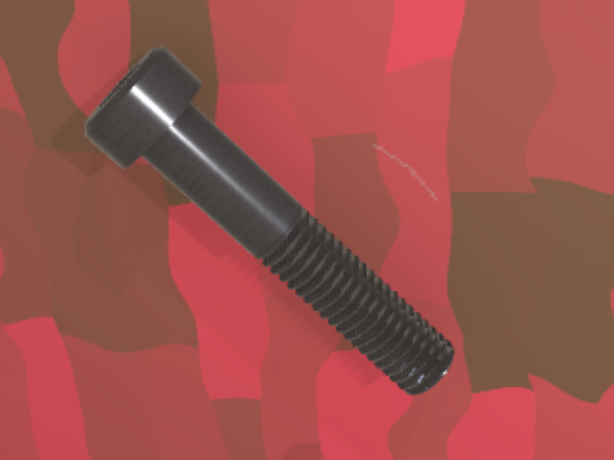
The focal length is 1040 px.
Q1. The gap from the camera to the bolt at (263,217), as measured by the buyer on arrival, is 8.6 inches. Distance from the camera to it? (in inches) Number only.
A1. 8.6

